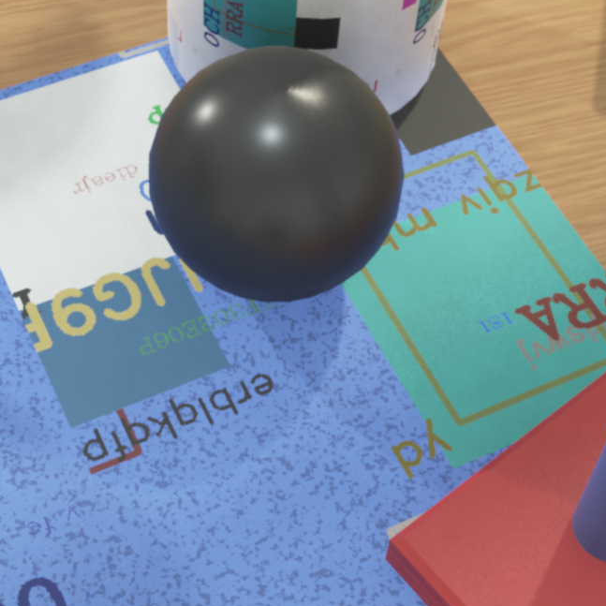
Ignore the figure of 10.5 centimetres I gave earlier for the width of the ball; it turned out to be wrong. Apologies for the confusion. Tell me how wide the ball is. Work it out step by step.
Distance from the camera ≈ 36.5 cm
Edges: (168, 104), (382, 242)
Apparent span = √((382 − 168)² + (242 − 104)²) = 255 px
Focal length ≈ 1440 px
Real span = distance from the camera × apparent span ÷ focal length = 36.5 × 255 ÷ 1440 = 6.5 cm
